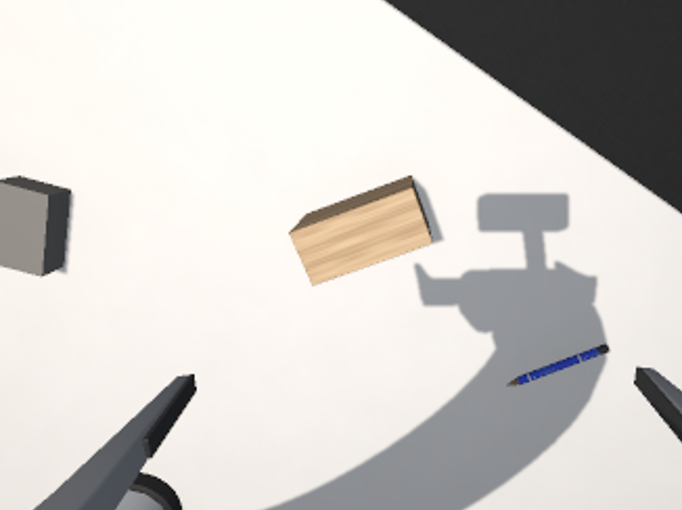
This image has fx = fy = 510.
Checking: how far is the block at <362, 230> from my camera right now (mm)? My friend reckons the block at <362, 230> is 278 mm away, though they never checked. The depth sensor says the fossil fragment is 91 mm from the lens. Roughly 386 mm.
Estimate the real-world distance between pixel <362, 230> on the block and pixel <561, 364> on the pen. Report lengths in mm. Roughly 244 mm.
